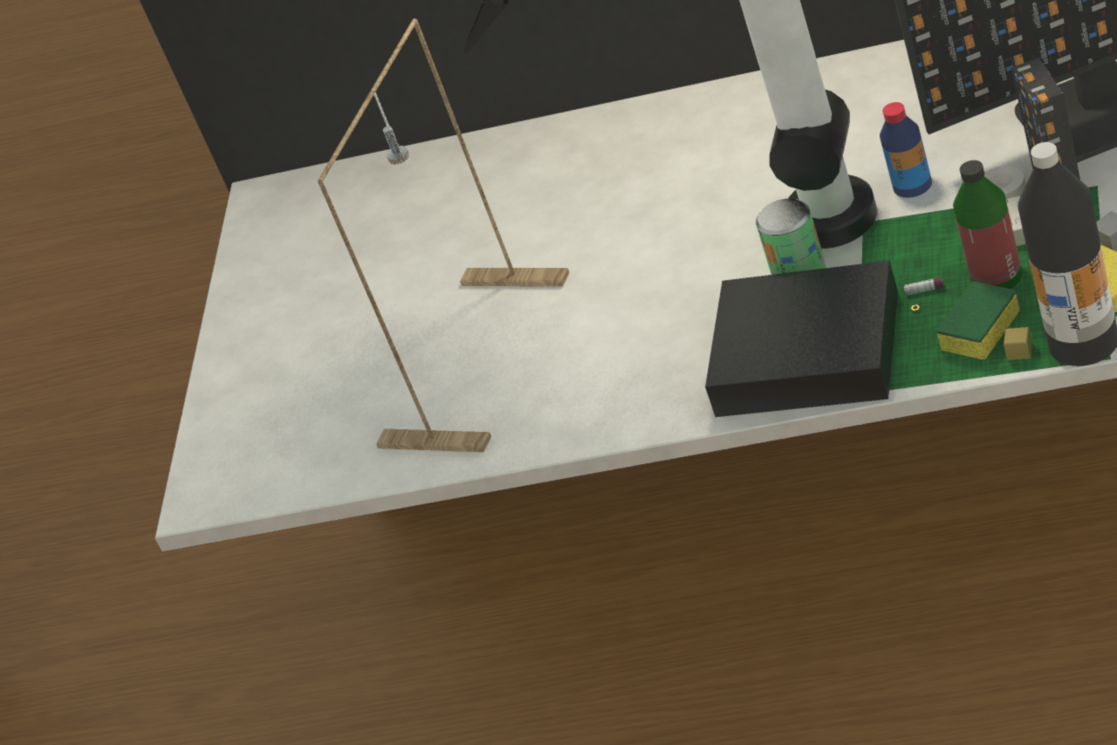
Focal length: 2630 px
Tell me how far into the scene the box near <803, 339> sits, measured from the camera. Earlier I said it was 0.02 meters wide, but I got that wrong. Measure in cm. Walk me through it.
Physical span ≈ 23.6 cm
Opposite edges: (711, 348), (894, 329)
Span in the image = √((894 - 711)² + (348 - 329)²) = 184 px
Distance from the camera = focal length · physical span / span in the image = 2630 · 23.6 / 184 = 337.3 cm
